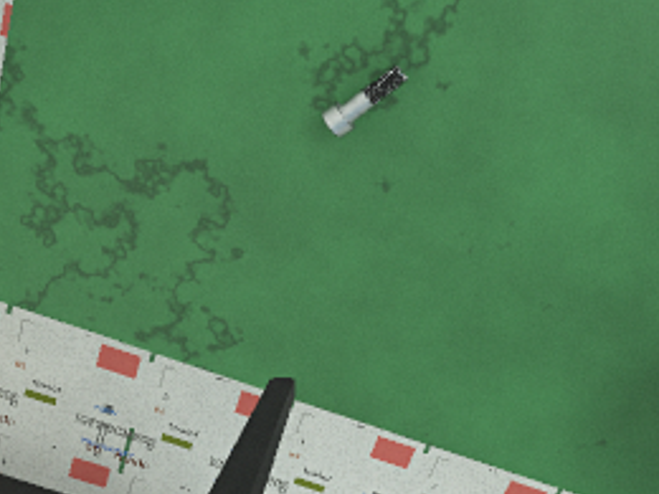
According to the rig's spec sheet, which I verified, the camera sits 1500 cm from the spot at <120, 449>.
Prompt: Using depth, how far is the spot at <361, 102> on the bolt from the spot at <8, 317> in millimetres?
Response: about 1309 mm

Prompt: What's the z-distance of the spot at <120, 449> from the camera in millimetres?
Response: I think there's been a mix-up: it looks like 1453 mm, not 1500 cm.

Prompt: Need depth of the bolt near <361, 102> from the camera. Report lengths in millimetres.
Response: about 233 mm

